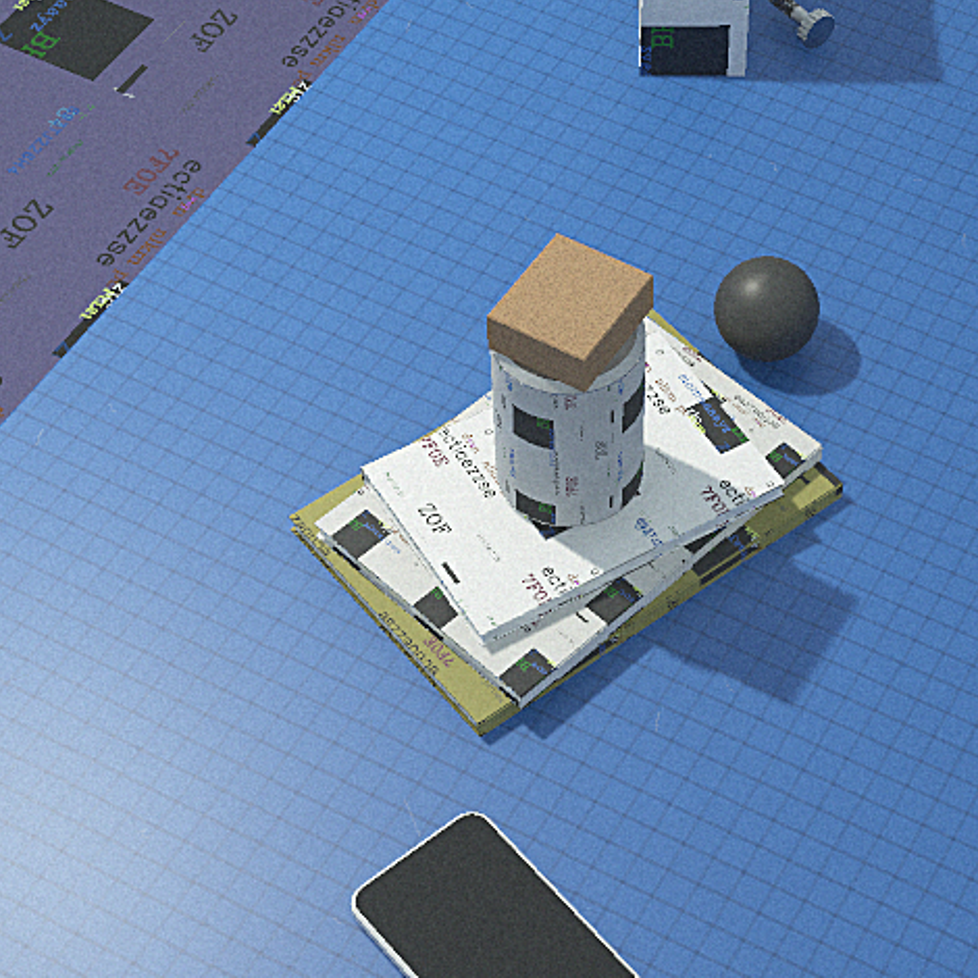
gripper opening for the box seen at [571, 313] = 0.06 metres.
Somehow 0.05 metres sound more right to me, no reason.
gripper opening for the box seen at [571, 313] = 0.06 metres.
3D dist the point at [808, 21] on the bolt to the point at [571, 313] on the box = 0.42 metres.
